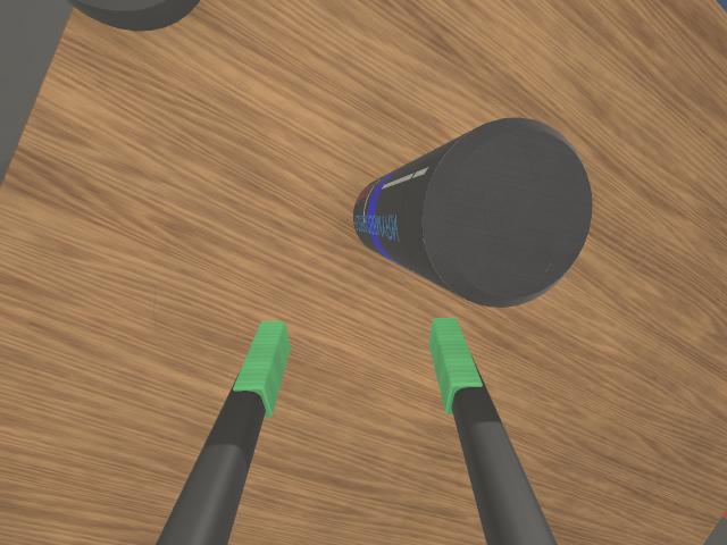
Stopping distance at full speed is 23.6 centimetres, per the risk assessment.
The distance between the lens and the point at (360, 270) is 21.5 centimetres.
